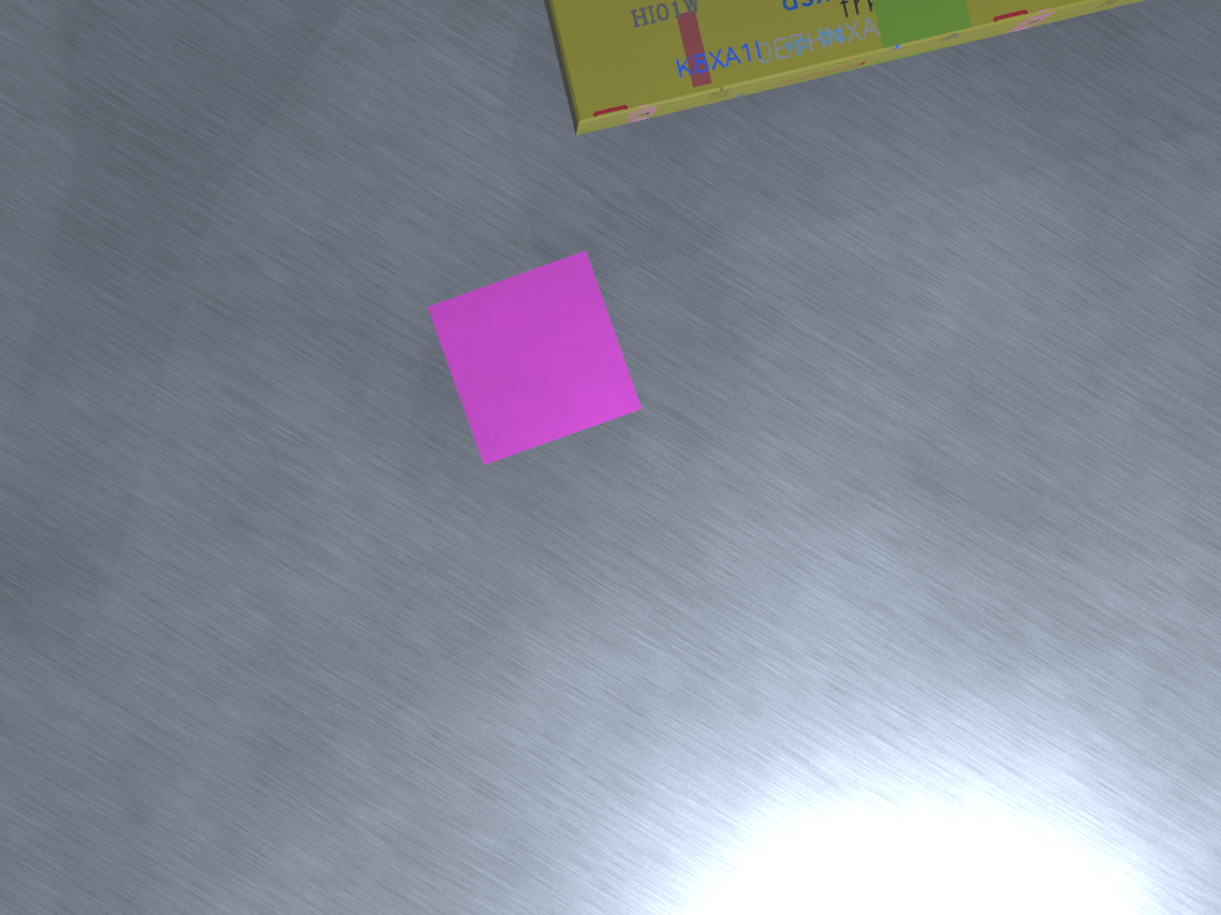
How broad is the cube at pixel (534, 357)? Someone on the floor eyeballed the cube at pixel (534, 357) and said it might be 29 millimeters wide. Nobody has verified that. 41 millimeters
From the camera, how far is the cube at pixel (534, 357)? 605 millimeters
